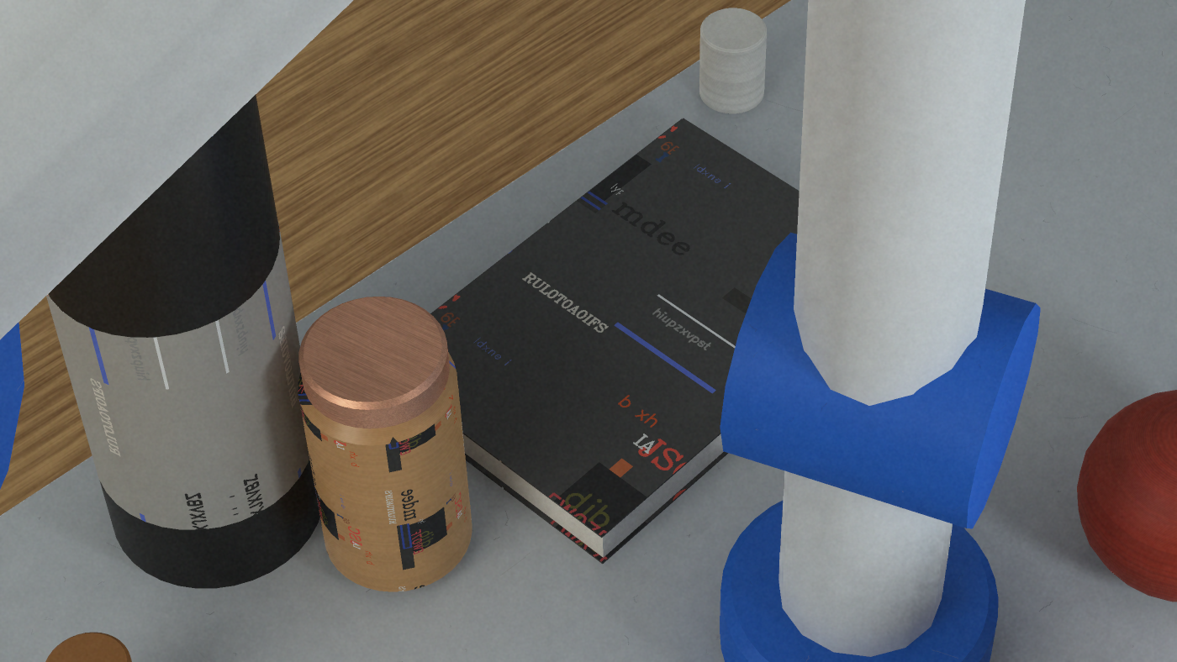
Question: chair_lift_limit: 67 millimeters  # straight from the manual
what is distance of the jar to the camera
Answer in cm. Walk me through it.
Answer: True size ≈ 5.8 cm
Opposite edges: (310, 457), (461, 430)
Size in the image = √((461 - 310)² + (457 - 430)²) = 153 px
Focal length ≈ 2450 px
Distance = focal length × true size / size in the image = 2450 × 5.8 / 153 = 92.9 cm
